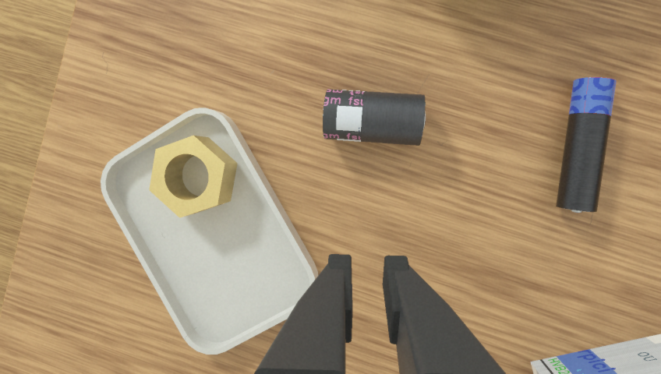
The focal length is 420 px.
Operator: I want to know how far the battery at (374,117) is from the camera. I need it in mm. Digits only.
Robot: 207
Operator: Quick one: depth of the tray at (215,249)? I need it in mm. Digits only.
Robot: 245
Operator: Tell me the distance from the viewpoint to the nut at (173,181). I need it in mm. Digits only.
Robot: 233
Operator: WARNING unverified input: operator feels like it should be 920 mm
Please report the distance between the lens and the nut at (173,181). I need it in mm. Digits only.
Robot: 233
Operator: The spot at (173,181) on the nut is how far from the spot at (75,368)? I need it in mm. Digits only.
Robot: 140
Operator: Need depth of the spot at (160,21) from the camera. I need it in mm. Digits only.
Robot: 243
